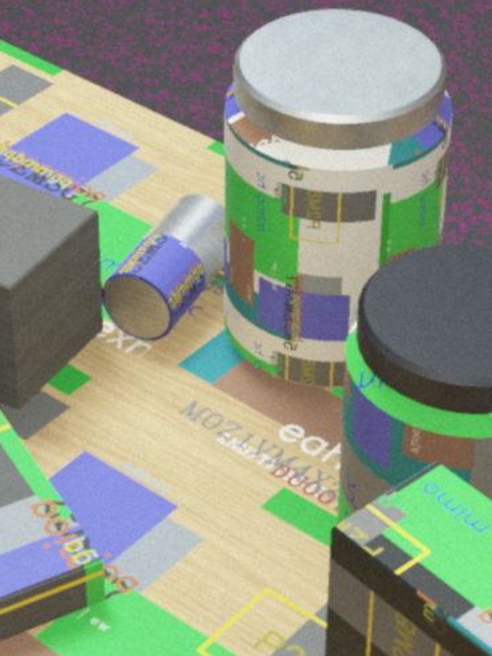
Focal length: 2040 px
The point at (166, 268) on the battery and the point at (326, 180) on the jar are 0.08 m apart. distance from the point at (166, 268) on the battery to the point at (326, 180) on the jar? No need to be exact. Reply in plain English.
0.08 m, going by the figure you gave.
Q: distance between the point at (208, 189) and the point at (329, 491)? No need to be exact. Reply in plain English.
Straight line: 0.15 m.
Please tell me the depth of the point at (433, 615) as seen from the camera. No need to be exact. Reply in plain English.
That's 0.38 m.
